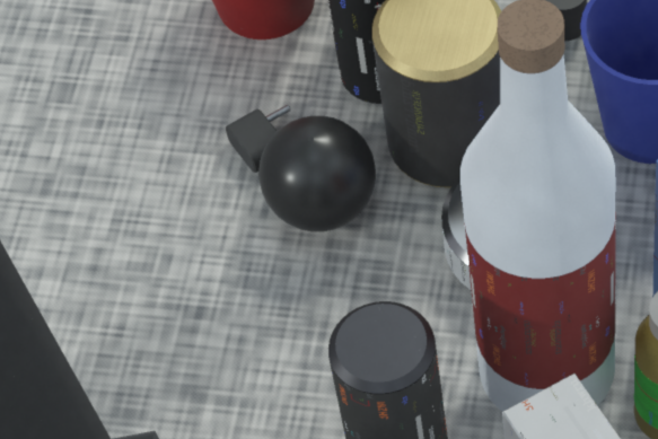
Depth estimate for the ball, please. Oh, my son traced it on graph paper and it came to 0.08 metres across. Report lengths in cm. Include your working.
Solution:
Physical size ≈ 8.0 cm, as given
Edge pixels: (276, 132), (358, 214)
Size in pixels = √((358 − 276)² + (214 − 132)²) = 116 px
Focal length ≈ 2240 px
Distance from the camera = focal length × physical size ÷ size in pixels = 2240 × 8.0 ÷ 116 = 154.5 cm
